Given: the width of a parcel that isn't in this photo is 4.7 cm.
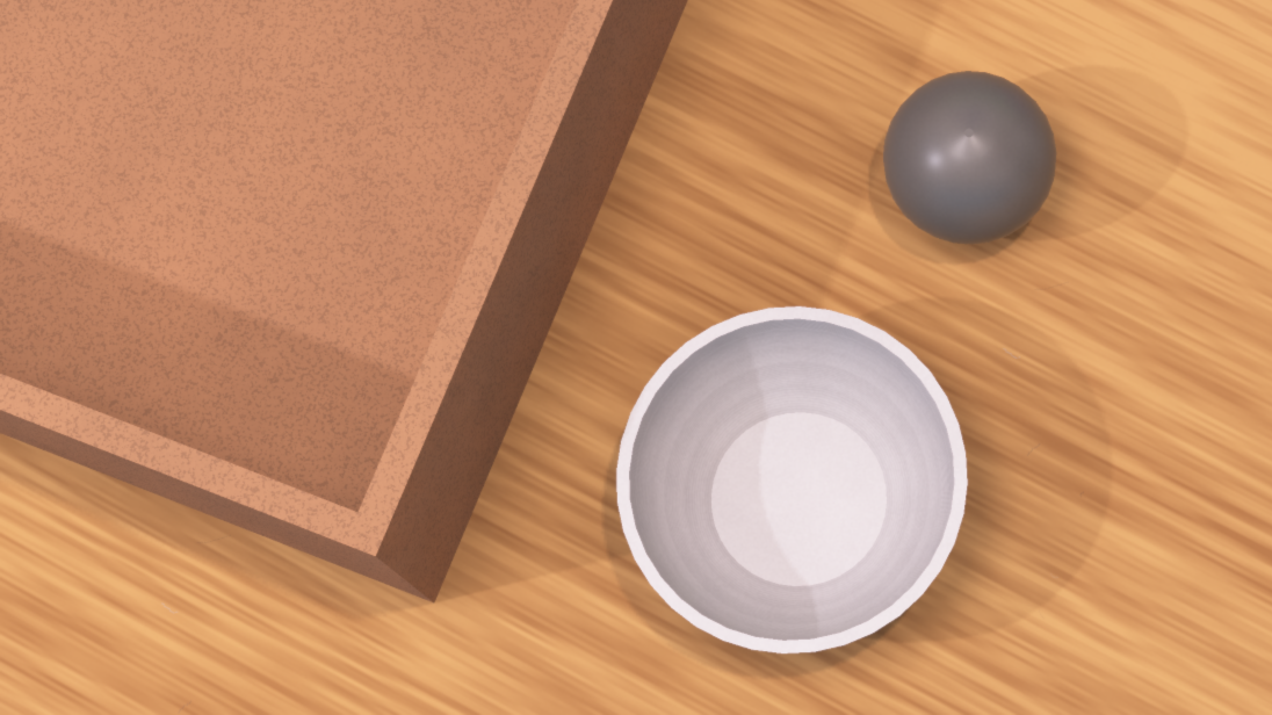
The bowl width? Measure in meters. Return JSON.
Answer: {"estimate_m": 0.083}
